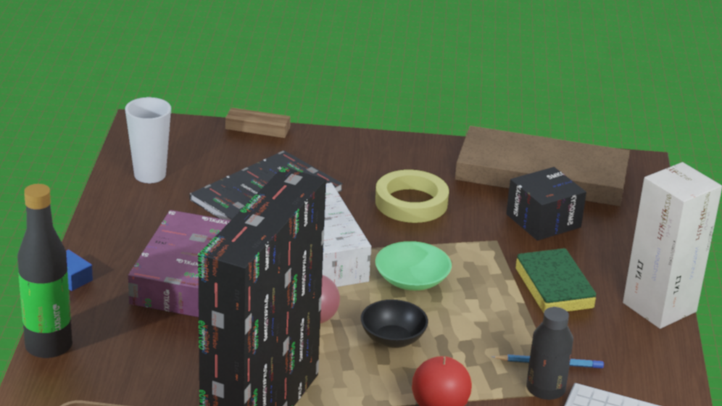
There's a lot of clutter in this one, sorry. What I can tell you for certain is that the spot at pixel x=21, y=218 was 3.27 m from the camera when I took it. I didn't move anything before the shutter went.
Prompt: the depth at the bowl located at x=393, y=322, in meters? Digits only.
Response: 1.92

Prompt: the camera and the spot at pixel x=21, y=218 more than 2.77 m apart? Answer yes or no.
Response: yes

